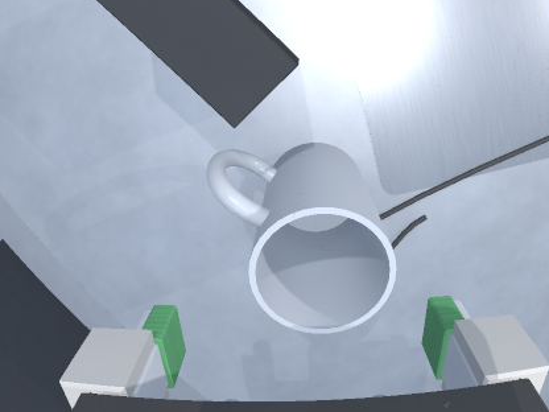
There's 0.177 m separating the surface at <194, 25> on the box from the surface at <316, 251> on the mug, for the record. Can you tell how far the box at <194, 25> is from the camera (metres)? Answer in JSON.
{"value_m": 0.197}
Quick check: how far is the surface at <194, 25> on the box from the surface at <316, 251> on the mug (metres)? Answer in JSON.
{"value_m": 0.177}
